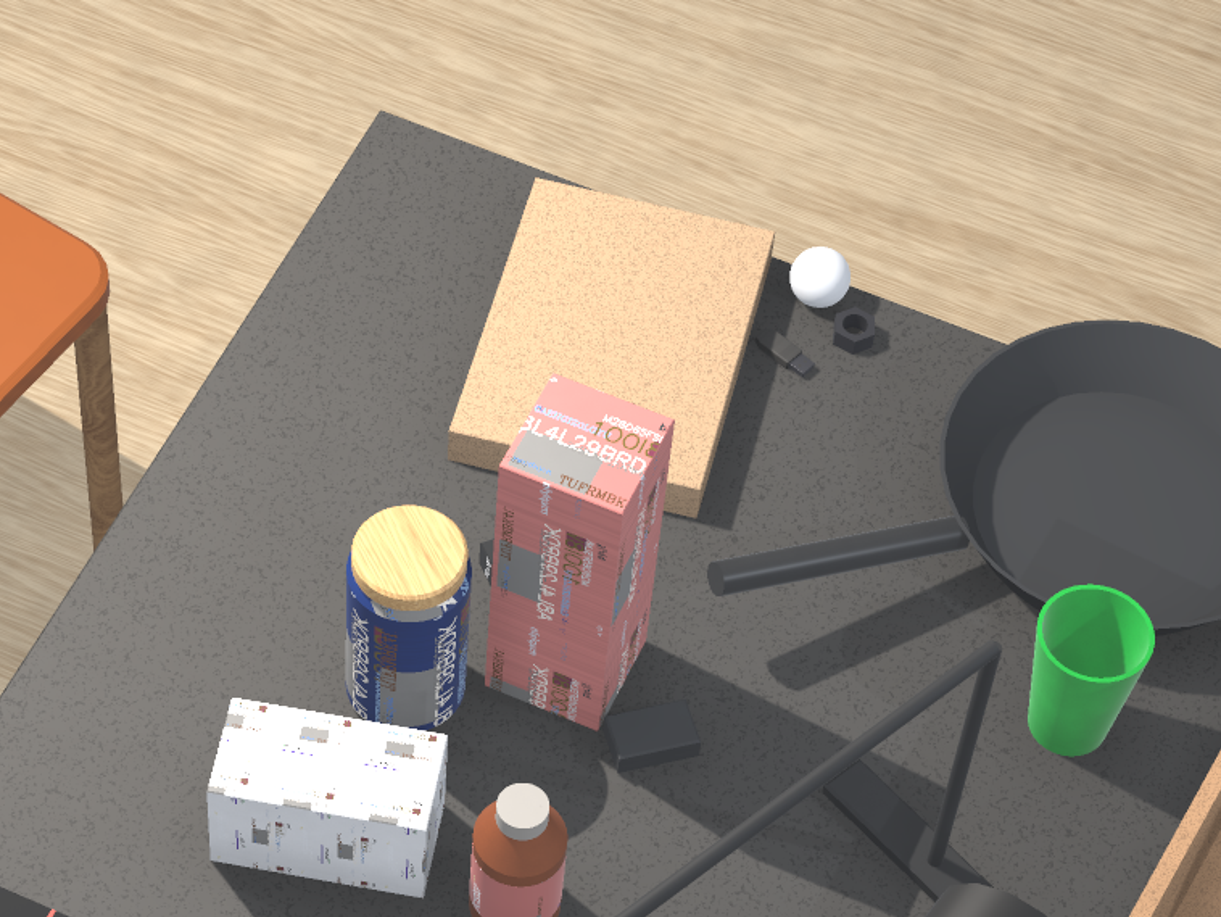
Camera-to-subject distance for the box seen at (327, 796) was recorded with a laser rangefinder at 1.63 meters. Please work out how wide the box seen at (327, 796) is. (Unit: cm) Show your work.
Distance from the camera ≈ 163.0 cm (from the question)
Edges: (211, 777), (441, 817)
Size in pixels = √((441 − 211)² + (817 − 777)²) = 233 px
Focal length ≈ 3600 px
Physical size = distance from the camera × size in pixels / focal length = 163.0 × 233 / 3600 = 10.5 cm
